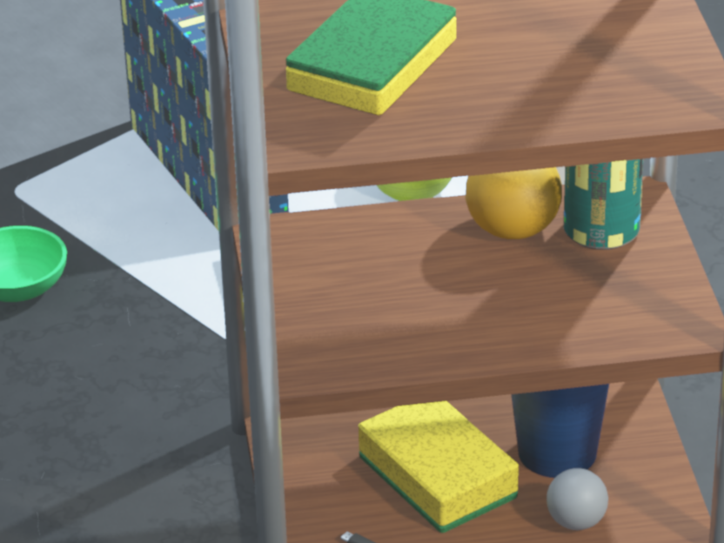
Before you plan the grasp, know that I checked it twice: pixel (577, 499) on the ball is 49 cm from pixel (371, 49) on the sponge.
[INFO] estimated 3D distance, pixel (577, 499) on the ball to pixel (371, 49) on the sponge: 49 cm.
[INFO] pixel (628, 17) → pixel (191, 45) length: 65 cm.
